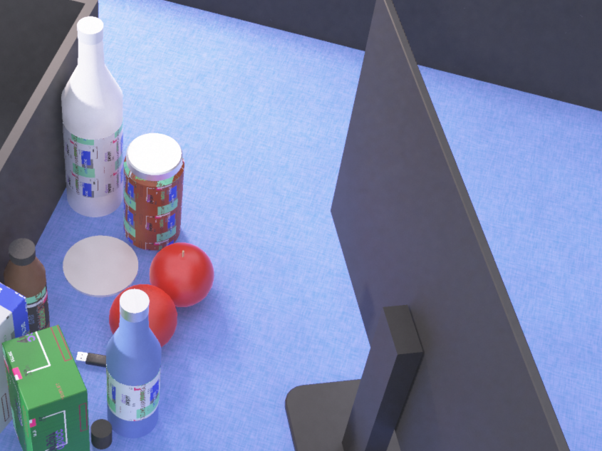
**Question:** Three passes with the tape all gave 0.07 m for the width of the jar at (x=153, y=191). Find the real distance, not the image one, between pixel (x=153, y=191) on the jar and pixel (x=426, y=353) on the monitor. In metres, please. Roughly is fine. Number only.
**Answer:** 0.43

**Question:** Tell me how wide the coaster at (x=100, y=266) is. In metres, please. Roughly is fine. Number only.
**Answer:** 0.09

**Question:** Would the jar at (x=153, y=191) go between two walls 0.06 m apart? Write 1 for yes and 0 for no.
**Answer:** 0

